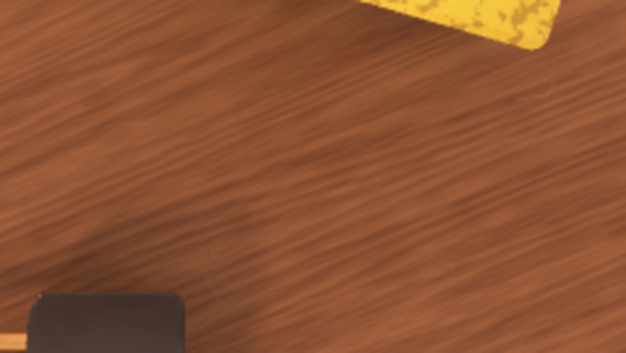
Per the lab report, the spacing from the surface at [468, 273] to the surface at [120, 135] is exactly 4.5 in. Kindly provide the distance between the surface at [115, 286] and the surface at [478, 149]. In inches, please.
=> The Euclidean distance from the surface at [115, 286] to the surface at [478, 149] measures 4.6 in.
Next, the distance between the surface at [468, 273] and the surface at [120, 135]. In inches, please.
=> In the real scene, the surface at [468, 273] and the surface at [120, 135] are separated by 4.5 in, point to point.
